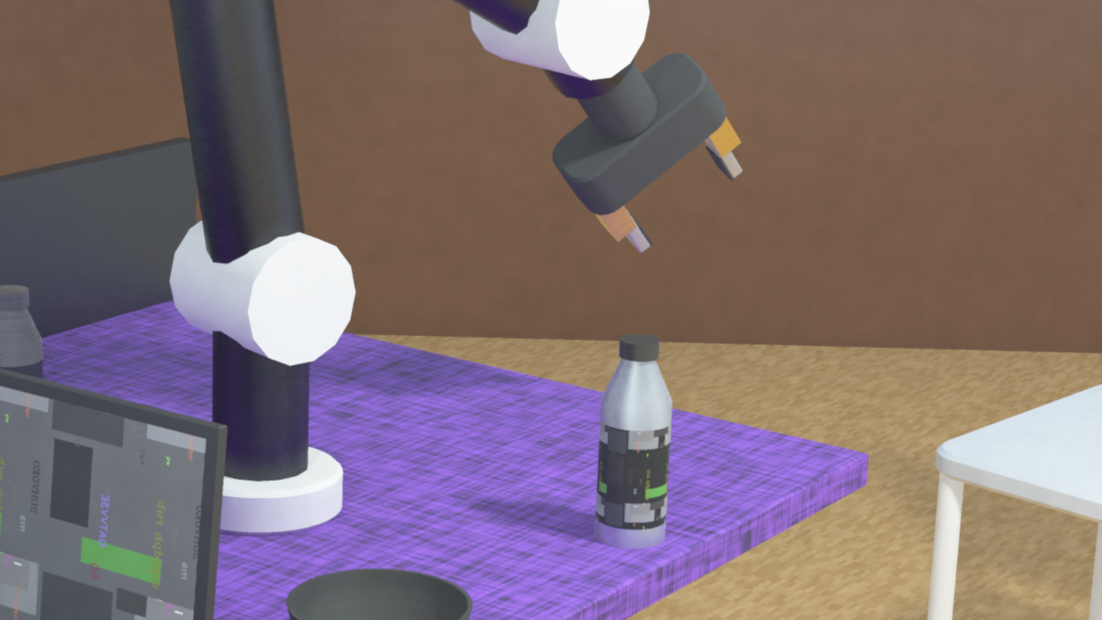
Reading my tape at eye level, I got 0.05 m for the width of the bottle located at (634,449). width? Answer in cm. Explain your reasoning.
Physical size ≈ 5.0 cm (from the question)
Answer: 5.0 cm
